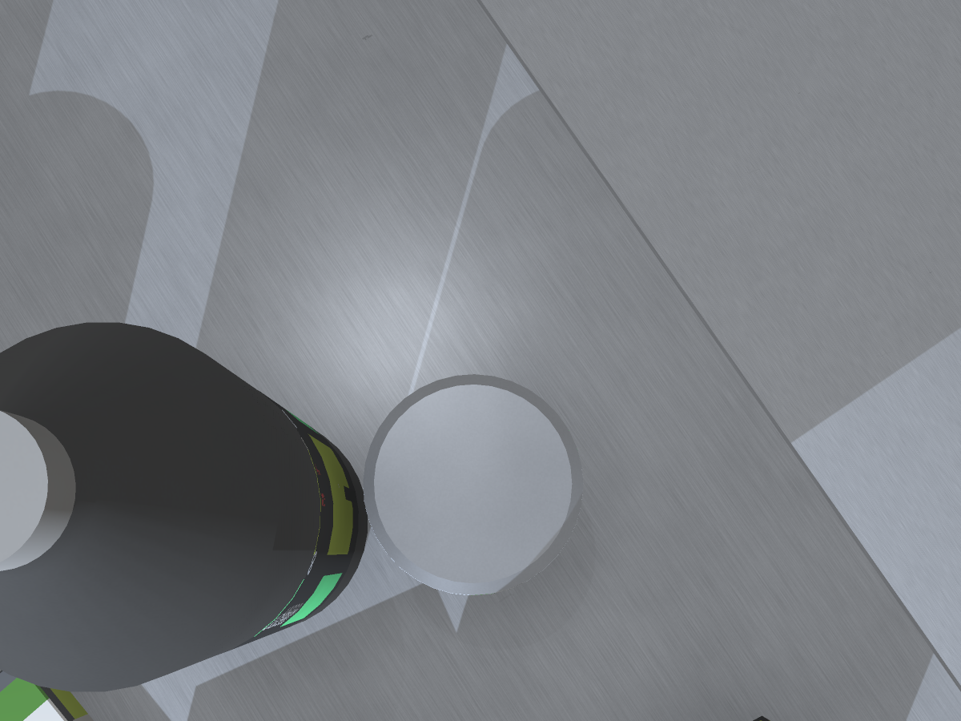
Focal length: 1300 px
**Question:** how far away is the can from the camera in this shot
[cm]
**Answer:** 43.2 cm

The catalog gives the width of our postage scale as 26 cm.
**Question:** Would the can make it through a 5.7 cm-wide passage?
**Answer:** no

